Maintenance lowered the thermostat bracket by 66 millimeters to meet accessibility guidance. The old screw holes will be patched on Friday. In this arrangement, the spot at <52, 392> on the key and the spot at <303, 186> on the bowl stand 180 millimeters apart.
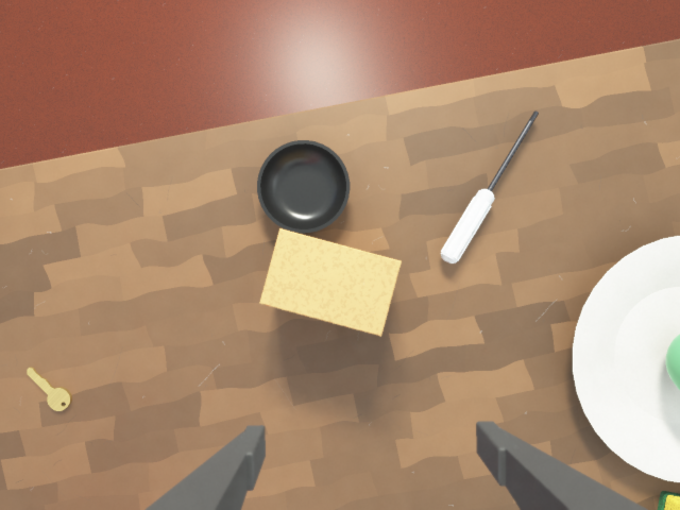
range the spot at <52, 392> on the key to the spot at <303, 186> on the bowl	180 millimeters
